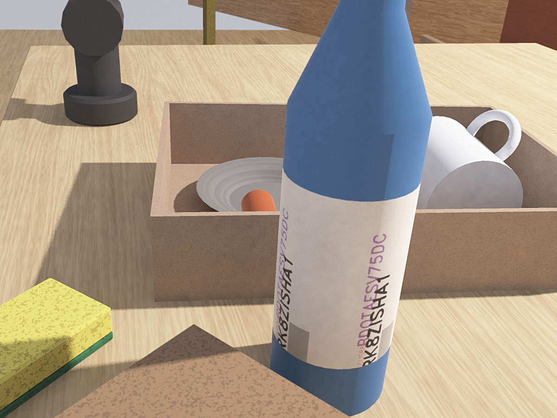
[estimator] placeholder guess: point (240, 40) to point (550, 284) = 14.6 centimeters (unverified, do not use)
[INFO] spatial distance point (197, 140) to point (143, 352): 31.6 centimeters
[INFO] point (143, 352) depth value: 41.1 centimeters
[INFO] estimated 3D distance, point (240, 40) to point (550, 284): 426.5 centimeters
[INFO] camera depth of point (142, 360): 30.9 centimeters
